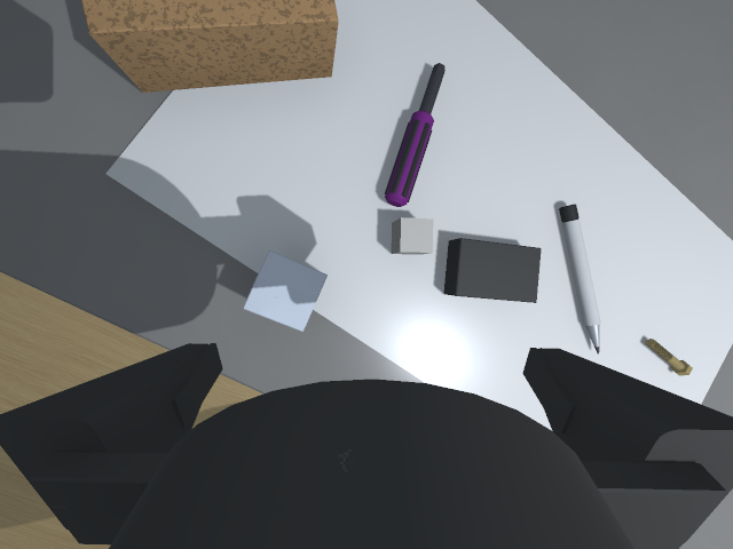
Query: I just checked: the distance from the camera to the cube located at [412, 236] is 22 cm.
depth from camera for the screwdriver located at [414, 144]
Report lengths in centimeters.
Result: The depth of the screwdriver located at [414, 144] is 23 cm.
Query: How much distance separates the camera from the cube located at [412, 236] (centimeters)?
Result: In camera coordinates, the cube located at [412, 236] has a depth of 22 cm.
